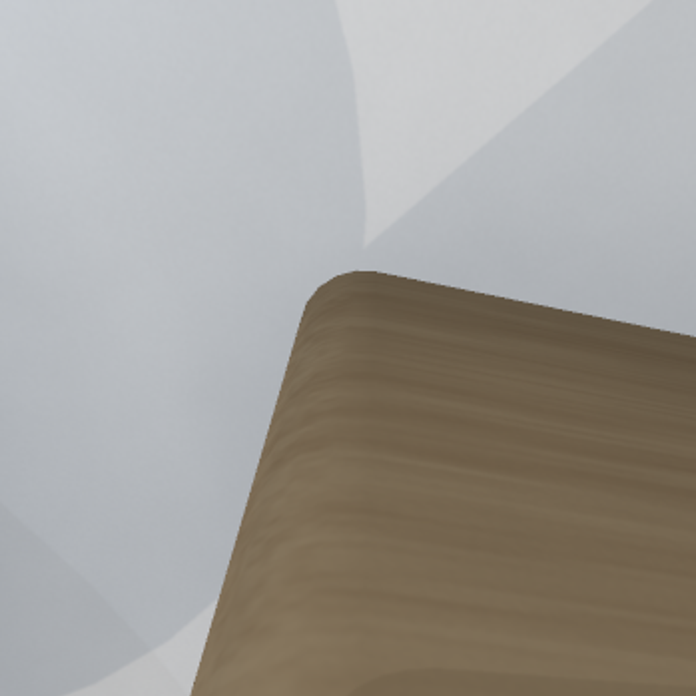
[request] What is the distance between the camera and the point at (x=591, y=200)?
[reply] 10.3 centimeters
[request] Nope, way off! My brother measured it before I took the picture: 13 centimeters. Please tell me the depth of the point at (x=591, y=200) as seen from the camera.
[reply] 13 centimeters
